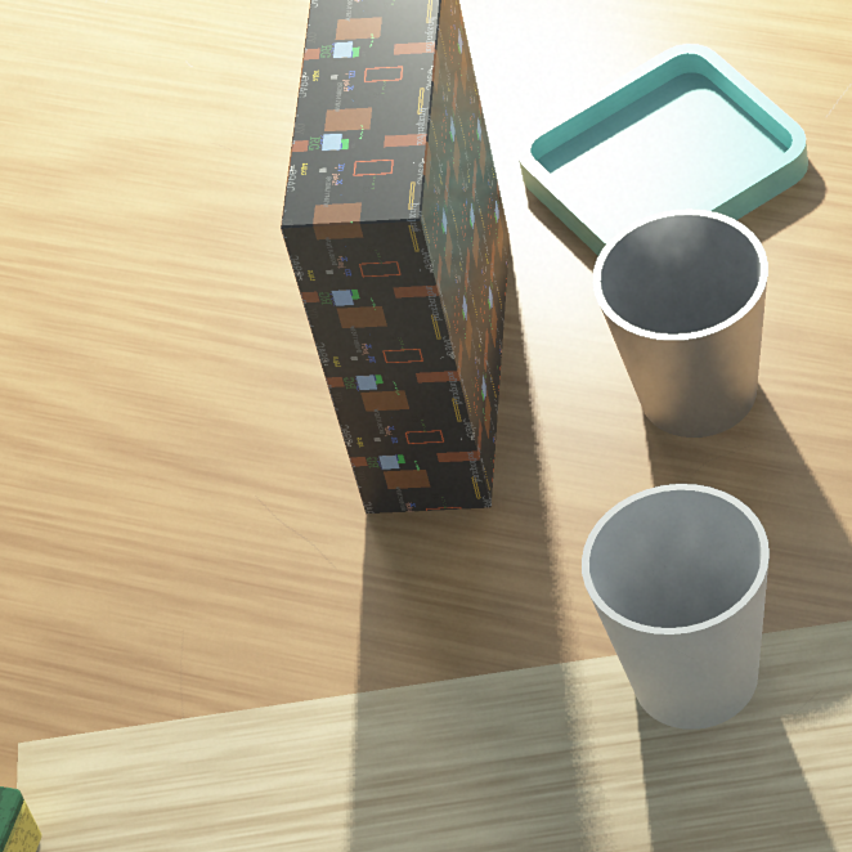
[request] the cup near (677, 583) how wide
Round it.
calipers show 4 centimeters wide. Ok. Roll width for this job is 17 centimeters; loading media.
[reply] 4 centimeters.
